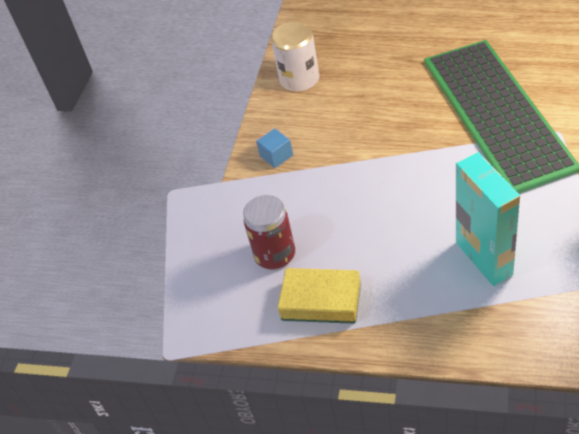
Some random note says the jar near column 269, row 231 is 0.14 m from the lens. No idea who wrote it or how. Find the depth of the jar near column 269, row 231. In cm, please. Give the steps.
Physical span ≈ 6.3 cm
Edges: (248, 238), (289, 226)
Apparent span = √((289 − 248)² + (238 − 226)²) = 43 px
Focal length ≈ 850 px
Distance = focal length × physical span ÷ apparent span = 850 × 6.3 ÷ 43 = 124.5 cm
